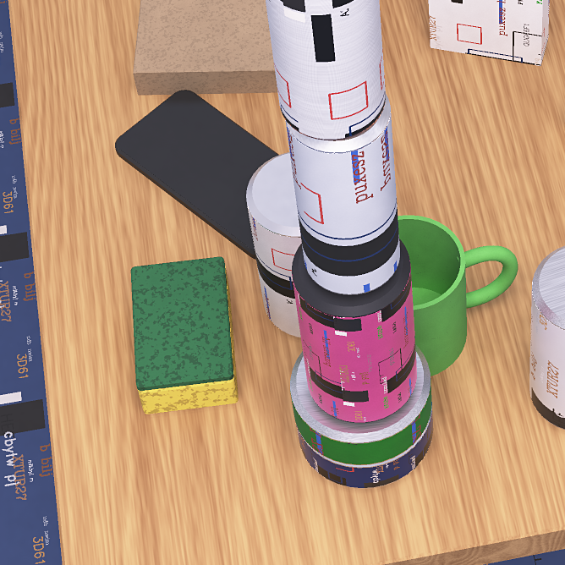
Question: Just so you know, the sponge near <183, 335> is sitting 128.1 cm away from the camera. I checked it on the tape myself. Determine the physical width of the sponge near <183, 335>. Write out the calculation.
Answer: Distance from the camera = 128.1 cm (as stated)
Edge pixels: (134, 339), (232, 331)
Size in the image = sqrt((232 - 134)**2 + (339 - 331)**2) = 98 px
Focal length ~ 2030 px
True size = distance from the camera * size in the image / focal length = 128.1 * 98 / 2030 = 6.2 cm
